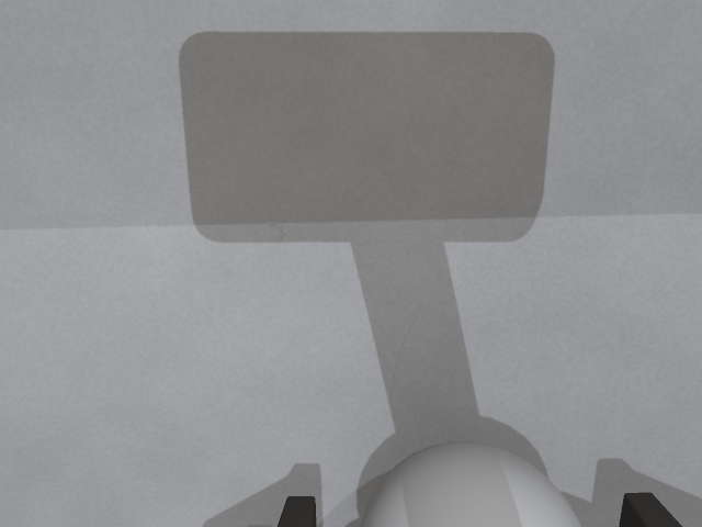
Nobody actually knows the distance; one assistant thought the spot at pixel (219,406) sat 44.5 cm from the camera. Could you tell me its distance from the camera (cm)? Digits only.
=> 11.1
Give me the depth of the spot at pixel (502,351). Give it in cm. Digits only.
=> 10.8
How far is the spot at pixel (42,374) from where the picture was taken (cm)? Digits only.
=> 10.9
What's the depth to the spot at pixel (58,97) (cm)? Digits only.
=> 9.4
